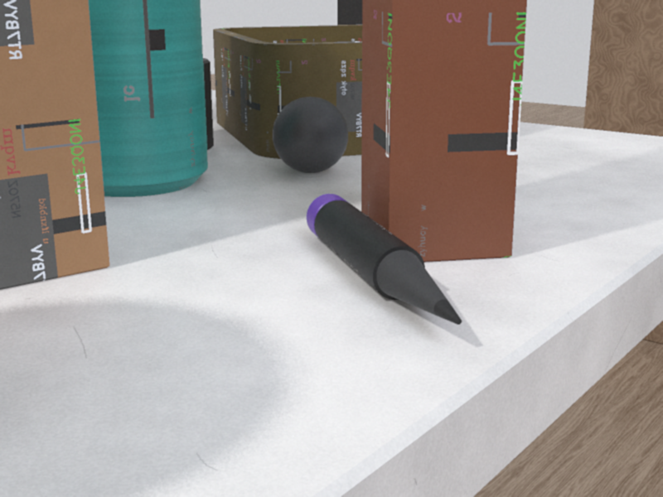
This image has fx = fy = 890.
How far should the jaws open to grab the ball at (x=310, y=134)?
3.2 cm

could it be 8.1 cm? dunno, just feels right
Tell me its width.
3.2 cm

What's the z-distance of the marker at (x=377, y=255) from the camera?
23.8 cm

